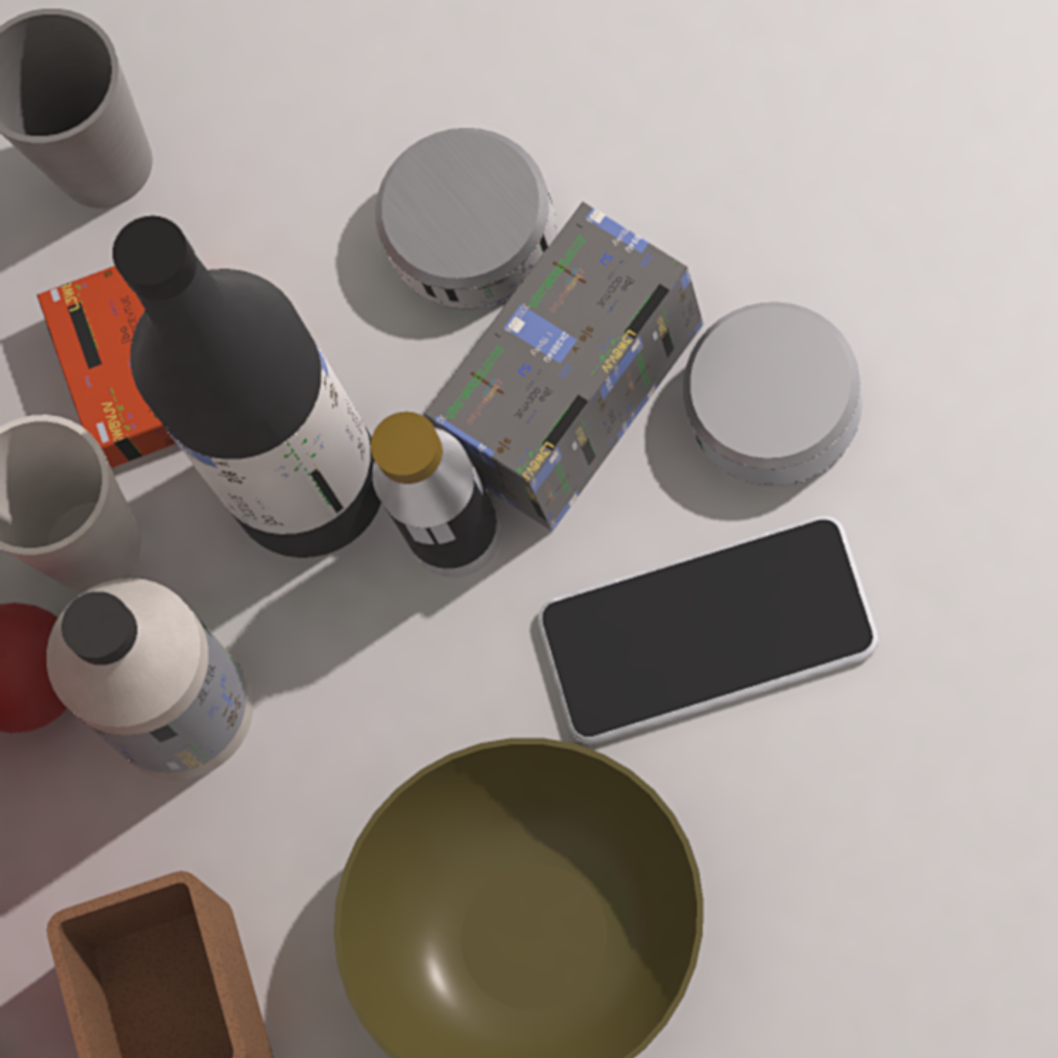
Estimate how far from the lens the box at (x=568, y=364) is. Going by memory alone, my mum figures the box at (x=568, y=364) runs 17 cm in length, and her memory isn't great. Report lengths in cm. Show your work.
Real size ≈ 13.8 cm
Edge pixels: (481, 481), (653, 246)
Apparent size = sqrt((653 - 481)^2 + (481 - 246)^2) = 291 px
Focal length ≈ 3340 px
Depth = focal length * real size / apparent size = 3340 * 13.8 / 291 = 158.4 cm
